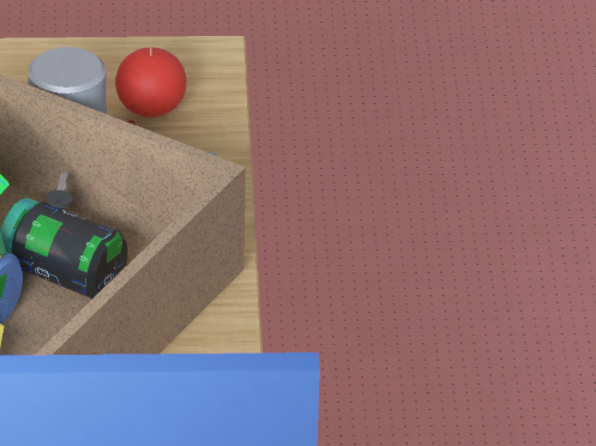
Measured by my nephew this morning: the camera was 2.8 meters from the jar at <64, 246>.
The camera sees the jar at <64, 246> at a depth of 2.8 meters.
